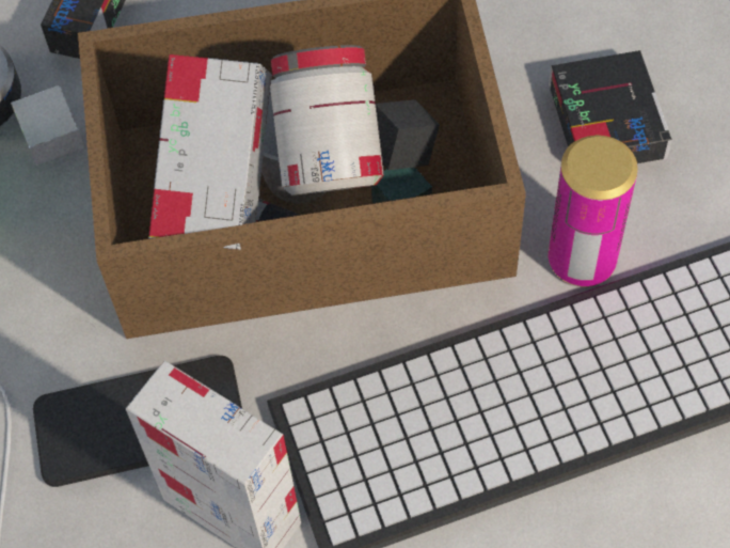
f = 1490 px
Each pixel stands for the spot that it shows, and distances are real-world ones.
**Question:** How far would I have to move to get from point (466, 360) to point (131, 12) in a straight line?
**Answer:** 44.1 centimeters.

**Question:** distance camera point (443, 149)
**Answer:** 120 centimeters.

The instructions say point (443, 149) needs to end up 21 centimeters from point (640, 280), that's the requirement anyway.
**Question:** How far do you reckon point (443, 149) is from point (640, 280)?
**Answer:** 19.4 centimeters.

